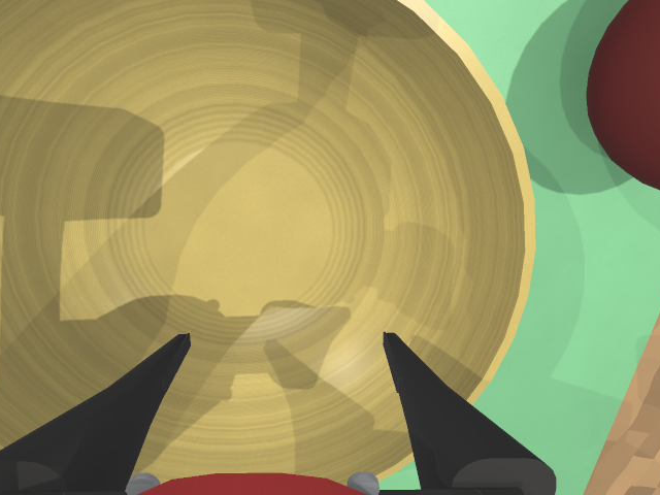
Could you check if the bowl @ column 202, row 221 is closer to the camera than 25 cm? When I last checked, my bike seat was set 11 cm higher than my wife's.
yes
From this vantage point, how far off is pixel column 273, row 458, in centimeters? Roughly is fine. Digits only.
16
